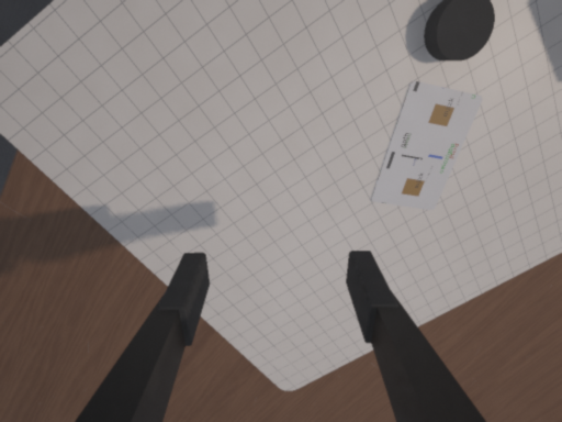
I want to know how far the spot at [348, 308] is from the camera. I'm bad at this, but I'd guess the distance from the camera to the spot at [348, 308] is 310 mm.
279 mm
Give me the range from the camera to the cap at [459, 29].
175 mm
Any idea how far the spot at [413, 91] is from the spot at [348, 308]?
185 mm
